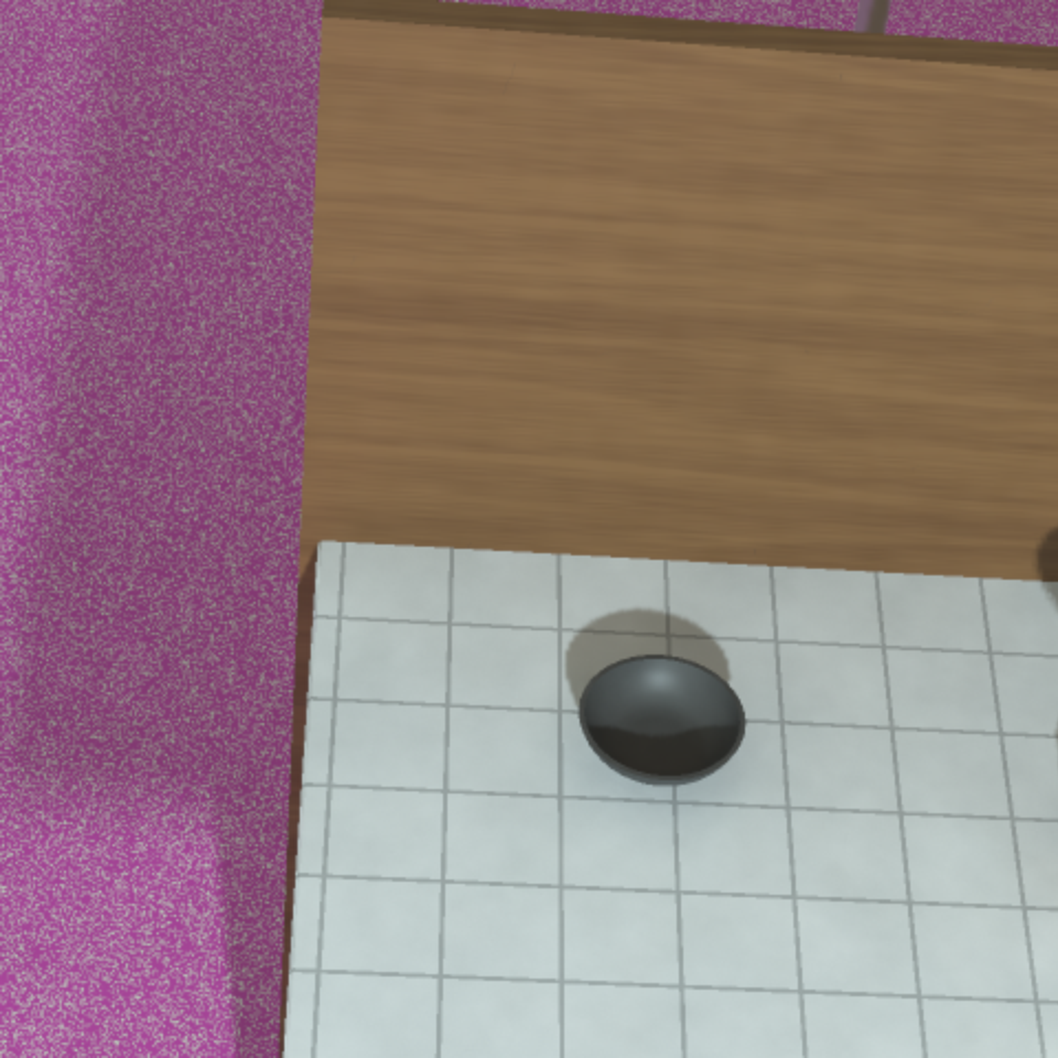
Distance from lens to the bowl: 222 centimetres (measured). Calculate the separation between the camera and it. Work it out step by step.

Depth ≈ 222.0 cm (as stated)
There's nothing to calculate: the depth is 222.0 cm.
